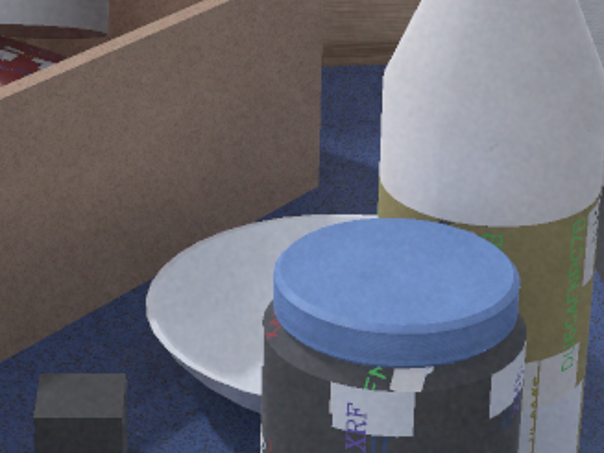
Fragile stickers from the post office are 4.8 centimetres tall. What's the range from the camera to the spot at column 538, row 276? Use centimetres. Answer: 72.9 centimetres.
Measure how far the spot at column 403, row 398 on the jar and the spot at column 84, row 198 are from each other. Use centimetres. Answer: 32.3 centimetres.
